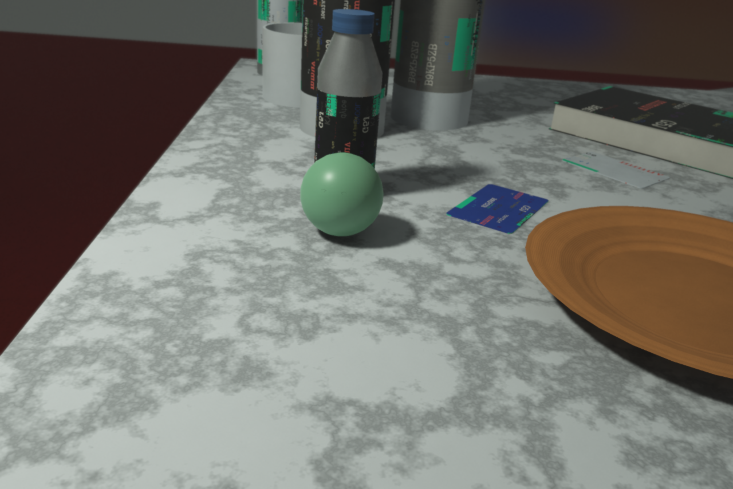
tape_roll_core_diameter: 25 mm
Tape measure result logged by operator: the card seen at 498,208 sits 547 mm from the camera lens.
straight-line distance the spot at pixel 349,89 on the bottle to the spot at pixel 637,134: 376 mm
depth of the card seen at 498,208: 547 mm
